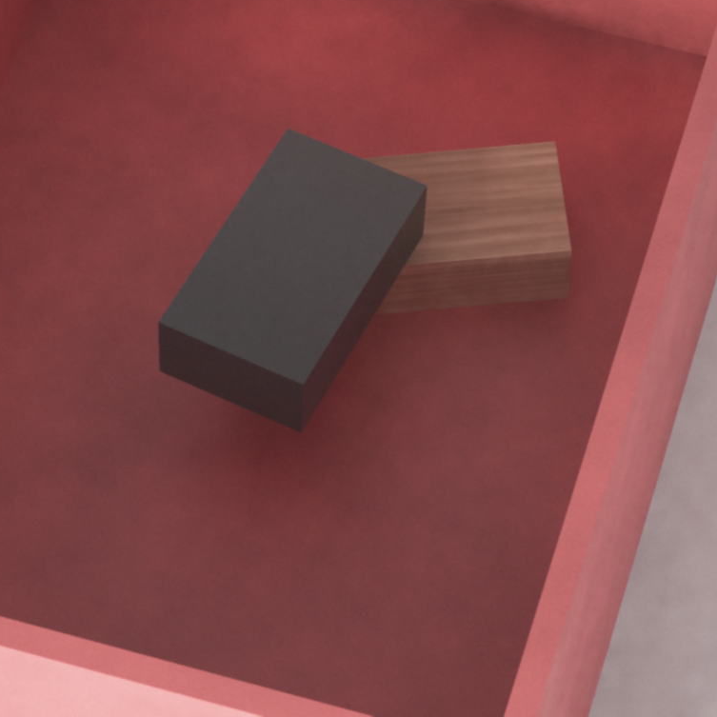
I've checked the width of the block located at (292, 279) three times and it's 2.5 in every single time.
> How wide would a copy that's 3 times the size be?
7.5 in
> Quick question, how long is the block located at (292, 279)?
4.1 in
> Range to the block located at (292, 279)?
46.4 in
